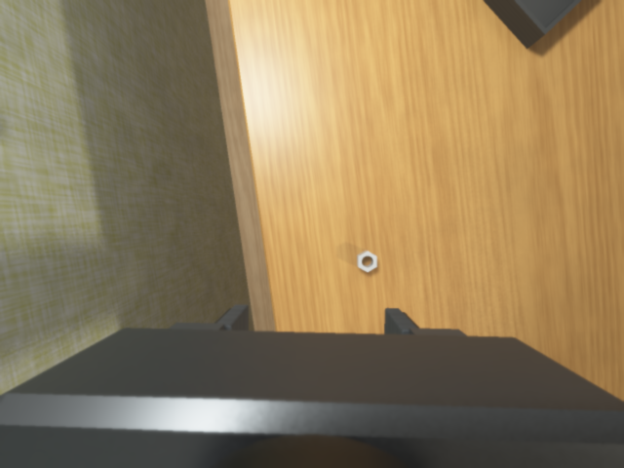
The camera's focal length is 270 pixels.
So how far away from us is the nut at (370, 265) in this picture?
23.6 cm.
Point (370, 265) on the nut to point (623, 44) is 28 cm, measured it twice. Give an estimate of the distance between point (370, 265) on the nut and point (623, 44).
28 cm.
